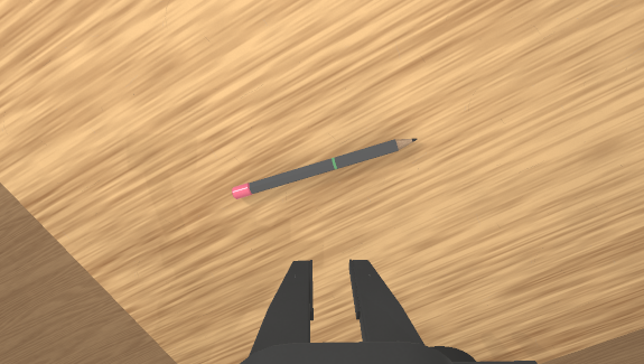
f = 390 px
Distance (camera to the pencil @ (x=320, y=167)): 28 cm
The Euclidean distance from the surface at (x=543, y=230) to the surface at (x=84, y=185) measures 36.4 cm.
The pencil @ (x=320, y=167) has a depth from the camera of 28 cm.
